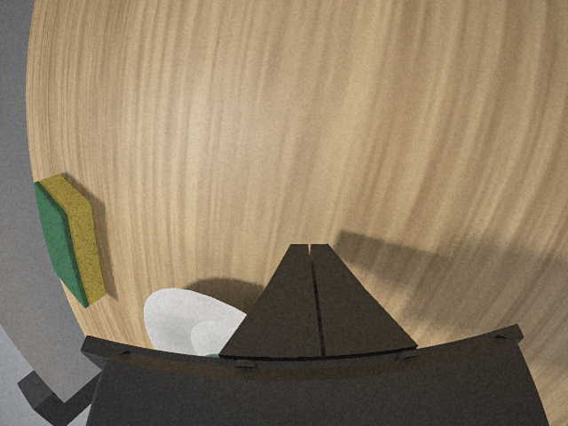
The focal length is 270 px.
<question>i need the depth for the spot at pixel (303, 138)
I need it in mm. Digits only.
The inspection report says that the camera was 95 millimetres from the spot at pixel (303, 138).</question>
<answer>95</answer>
